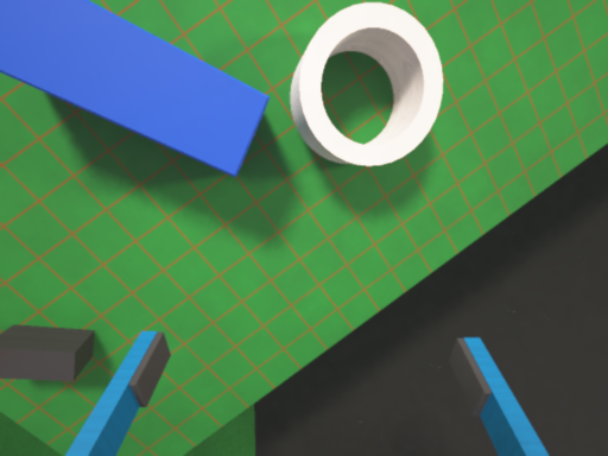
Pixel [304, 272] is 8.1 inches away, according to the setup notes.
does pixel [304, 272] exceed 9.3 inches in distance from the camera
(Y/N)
N

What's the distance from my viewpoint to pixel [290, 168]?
7.4 inches

